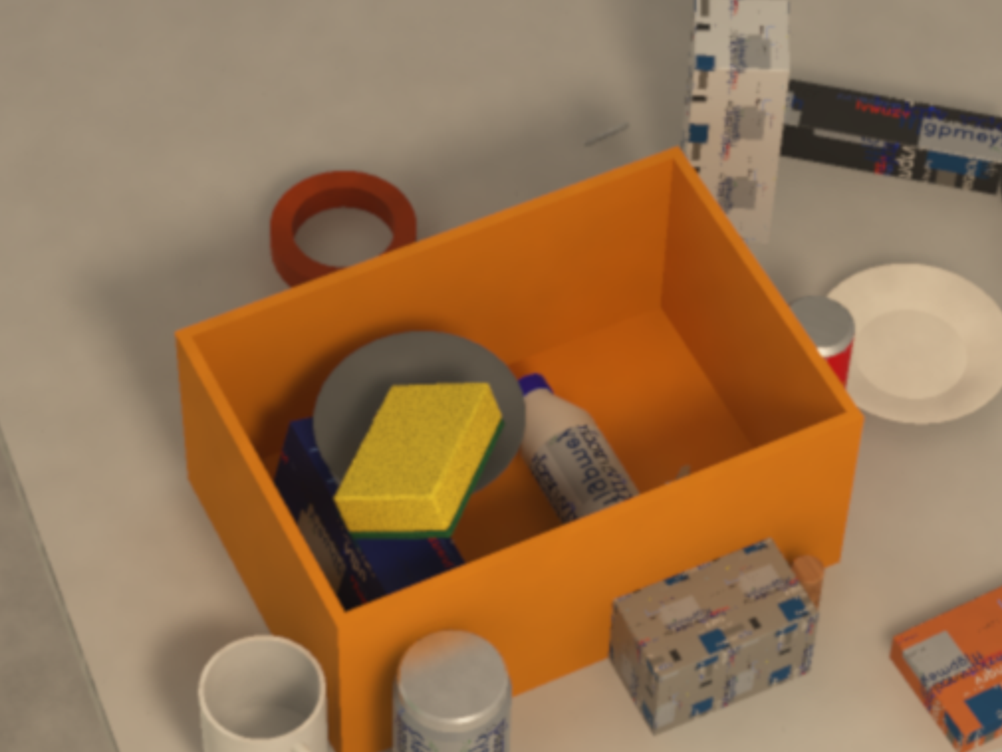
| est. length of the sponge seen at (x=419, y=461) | 0.4 ft |
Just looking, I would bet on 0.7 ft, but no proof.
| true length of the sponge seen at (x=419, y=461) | 0.4 ft |
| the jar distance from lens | 7.3 ft |
